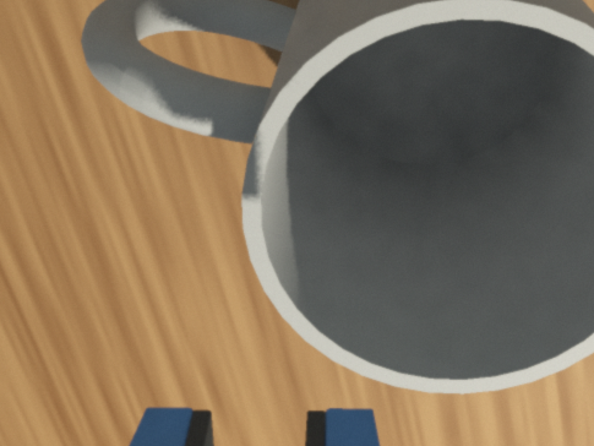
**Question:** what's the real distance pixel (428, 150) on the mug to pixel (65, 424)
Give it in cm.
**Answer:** 15.1 cm.

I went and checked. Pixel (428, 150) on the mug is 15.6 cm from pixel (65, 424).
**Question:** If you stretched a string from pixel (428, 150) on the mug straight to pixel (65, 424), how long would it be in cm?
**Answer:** 15.6 cm.

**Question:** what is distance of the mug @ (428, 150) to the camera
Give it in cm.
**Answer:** 23.3 cm.

